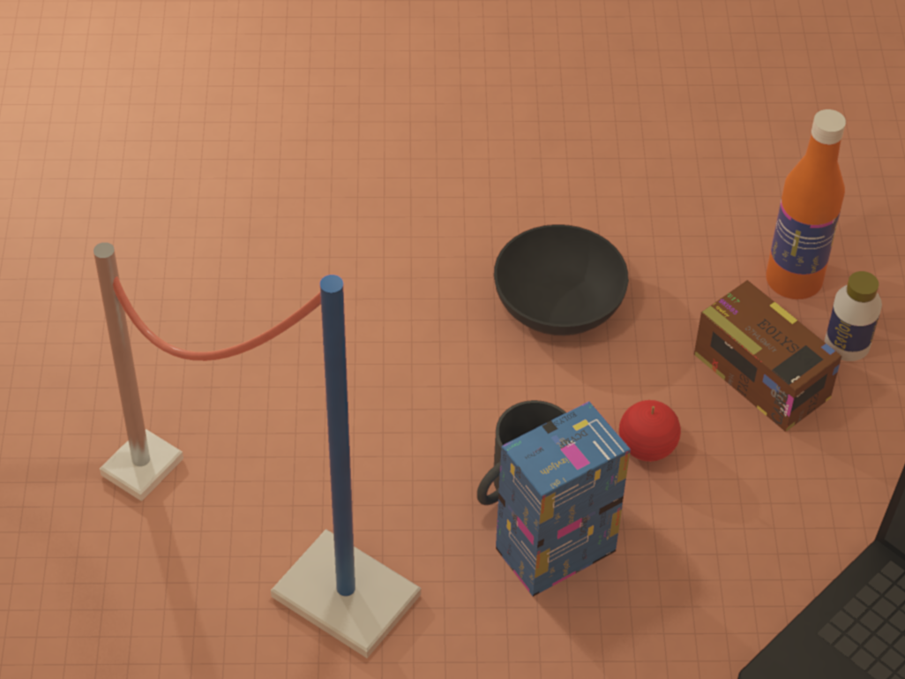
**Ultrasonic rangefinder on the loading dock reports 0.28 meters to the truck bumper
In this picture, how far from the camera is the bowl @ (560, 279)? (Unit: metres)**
2.13

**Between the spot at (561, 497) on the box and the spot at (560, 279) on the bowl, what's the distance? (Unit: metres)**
0.4

